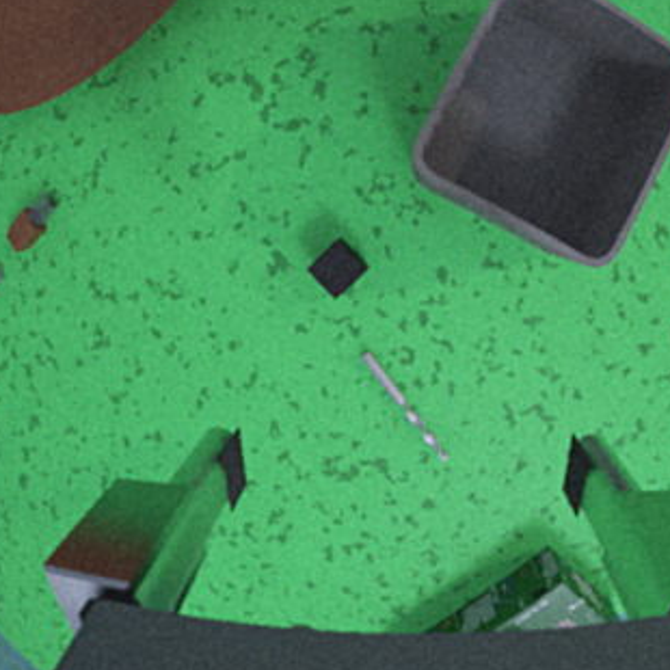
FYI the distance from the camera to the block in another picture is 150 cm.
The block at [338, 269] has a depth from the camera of 22.5 cm.
